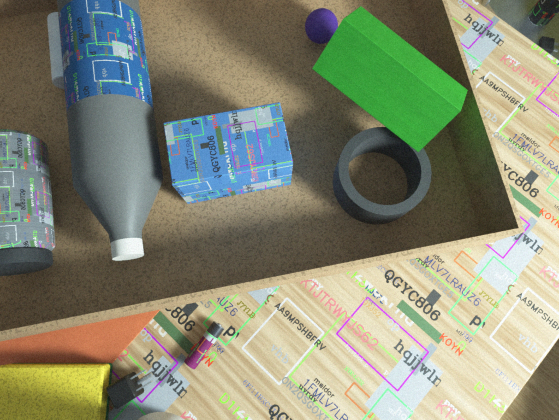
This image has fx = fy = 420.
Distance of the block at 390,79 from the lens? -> The block at 390,79 sits 402 millimetres from the camera.
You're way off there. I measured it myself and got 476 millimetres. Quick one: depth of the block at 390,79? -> The depth of the block at 390,79 is 476 millimetres.
